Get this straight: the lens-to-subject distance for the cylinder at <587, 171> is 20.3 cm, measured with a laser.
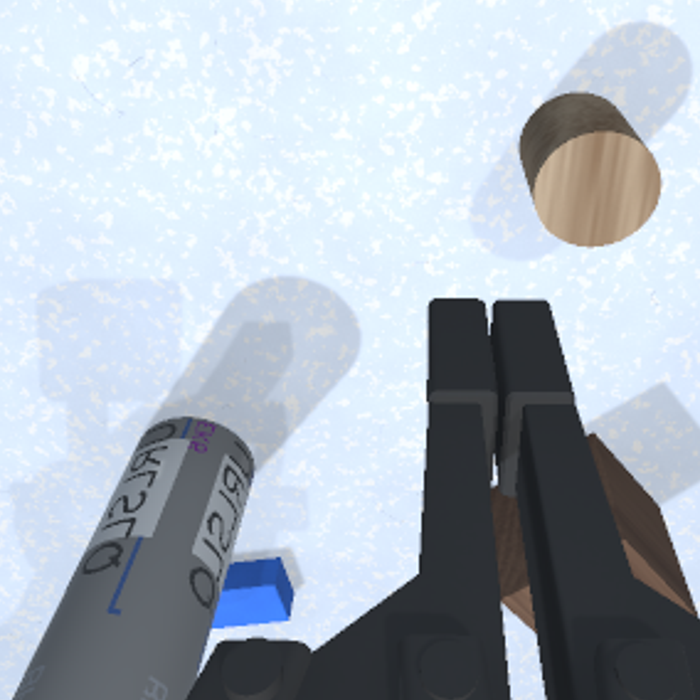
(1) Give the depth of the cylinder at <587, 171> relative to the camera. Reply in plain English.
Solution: That's given as 20.3 cm.
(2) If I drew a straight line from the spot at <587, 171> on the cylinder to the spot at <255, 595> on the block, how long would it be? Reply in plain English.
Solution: 25.5 cm
